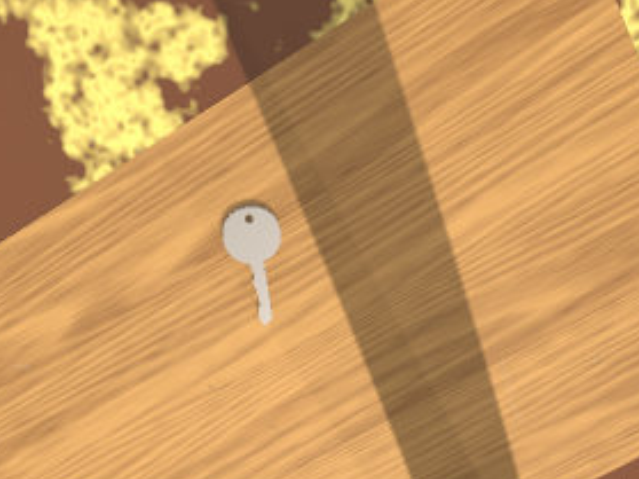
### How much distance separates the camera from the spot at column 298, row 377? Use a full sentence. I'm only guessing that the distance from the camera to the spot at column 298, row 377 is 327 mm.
The camera is separated from the spot at column 298, row 377 by 386 mm.

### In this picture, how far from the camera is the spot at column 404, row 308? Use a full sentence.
The camera depth at the spot at column 404, row 308 is 379 mm.

